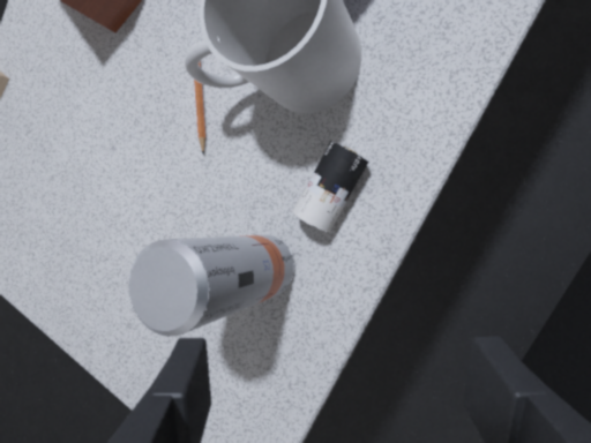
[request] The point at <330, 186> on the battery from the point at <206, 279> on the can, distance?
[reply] 120 mm
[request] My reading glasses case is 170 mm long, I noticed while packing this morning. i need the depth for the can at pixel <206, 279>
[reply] 207 mm
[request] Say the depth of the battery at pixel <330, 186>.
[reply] 286 mm
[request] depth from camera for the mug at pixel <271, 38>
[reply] 332 mm
